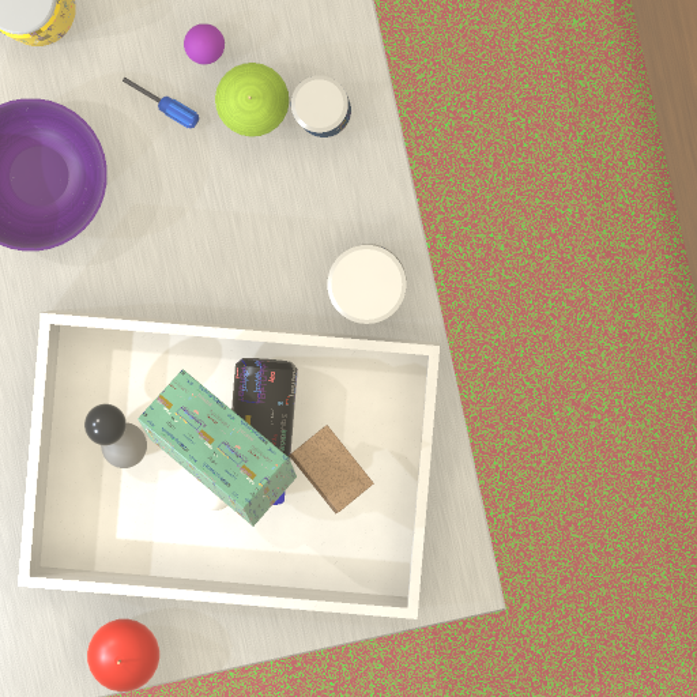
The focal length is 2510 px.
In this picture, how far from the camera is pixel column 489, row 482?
3.2 metres

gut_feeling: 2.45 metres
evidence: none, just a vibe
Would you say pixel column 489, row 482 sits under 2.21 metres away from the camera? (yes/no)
No

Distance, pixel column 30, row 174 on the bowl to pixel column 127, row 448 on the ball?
0.28 metres

